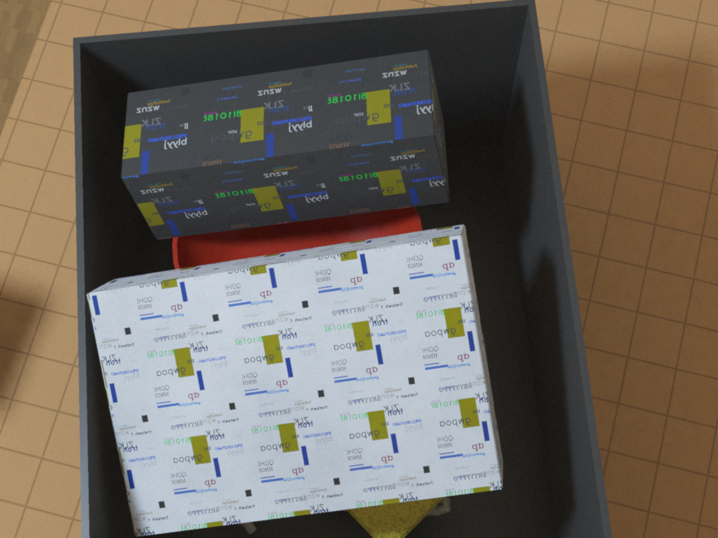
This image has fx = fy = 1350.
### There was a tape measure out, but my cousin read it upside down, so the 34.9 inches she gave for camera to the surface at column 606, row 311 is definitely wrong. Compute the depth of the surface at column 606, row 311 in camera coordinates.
40.8 inches

